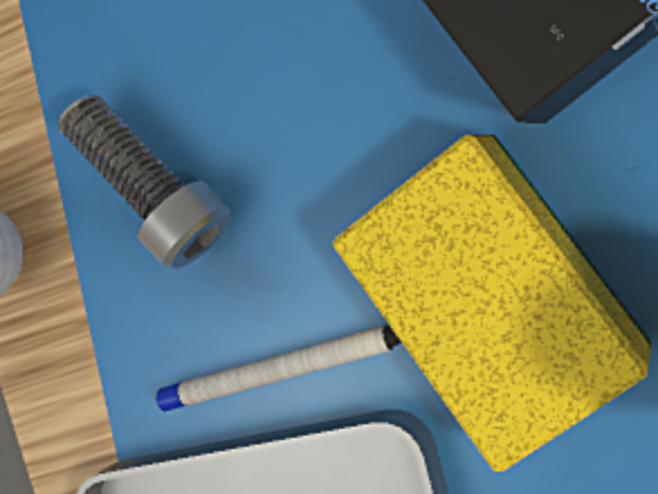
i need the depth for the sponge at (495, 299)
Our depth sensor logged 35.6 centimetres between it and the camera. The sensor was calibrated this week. 35.6 centimetres
